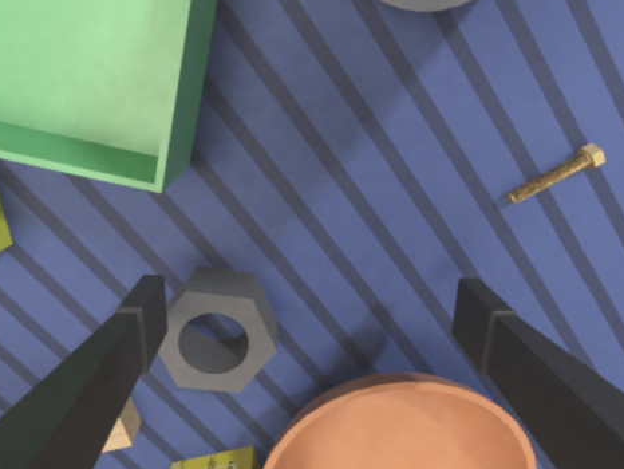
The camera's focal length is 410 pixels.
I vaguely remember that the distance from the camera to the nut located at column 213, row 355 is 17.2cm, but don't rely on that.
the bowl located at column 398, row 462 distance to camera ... 18.9cm
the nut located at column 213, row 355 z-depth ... 15.5cm
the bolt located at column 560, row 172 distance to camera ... 14.7cm
